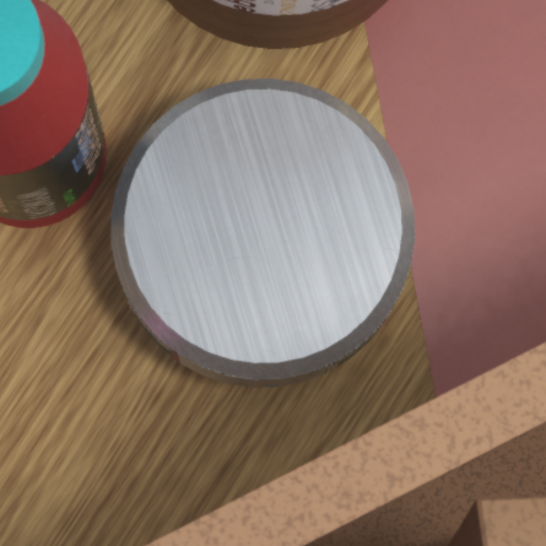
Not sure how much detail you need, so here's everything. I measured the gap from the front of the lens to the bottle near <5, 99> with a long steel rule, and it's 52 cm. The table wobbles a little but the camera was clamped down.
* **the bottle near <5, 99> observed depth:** 52 cm
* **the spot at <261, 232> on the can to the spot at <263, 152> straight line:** 2.3 cm
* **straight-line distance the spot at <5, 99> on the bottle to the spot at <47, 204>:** 10 cm
